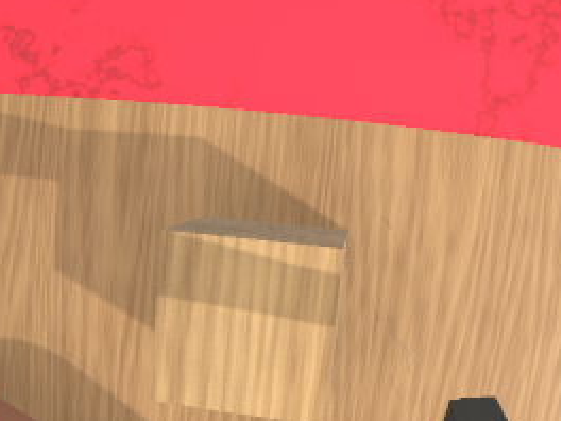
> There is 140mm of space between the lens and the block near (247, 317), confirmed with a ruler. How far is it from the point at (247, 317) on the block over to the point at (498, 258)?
70mm.
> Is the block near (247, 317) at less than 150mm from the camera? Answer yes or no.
Yes.
